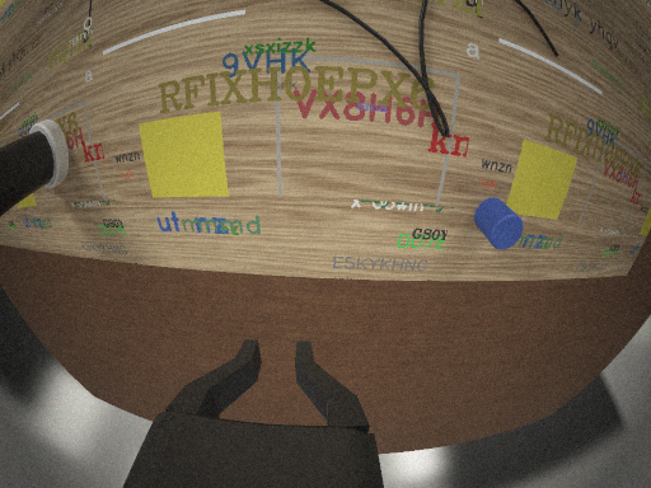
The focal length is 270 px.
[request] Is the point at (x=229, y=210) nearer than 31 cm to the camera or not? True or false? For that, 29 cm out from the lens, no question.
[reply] true
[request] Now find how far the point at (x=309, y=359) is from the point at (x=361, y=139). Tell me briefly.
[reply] Going straight from the point at (x=361, y=139) to the point at (x=309, y=359) covers 20 cm.
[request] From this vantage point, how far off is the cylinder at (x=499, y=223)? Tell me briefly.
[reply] The camera sees the cylinder at (x=499, y=223) at a depth of 23 cm.
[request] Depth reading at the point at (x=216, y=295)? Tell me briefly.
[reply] The camera is separated from the point at (x=216, y=295) by 150 cm.
